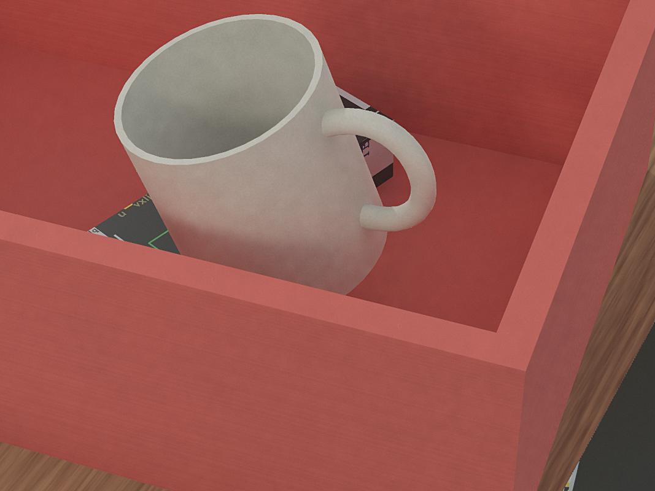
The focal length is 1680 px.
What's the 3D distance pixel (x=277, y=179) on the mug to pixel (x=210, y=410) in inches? 3.6 inches
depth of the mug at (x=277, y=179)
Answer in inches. 24.8 inches
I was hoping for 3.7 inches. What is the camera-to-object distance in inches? 24.8 inches
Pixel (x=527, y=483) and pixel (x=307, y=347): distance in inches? 4.3 inches
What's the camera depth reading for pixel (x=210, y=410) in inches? 24.9 inches
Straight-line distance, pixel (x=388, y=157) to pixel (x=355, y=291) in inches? 3.1 inches
